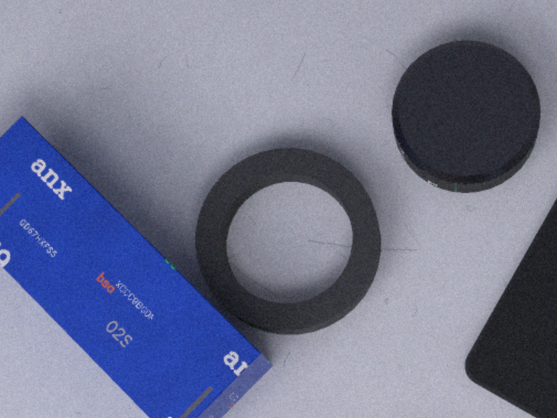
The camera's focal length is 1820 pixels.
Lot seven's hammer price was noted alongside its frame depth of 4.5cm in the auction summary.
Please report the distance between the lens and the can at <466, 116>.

104.7cm

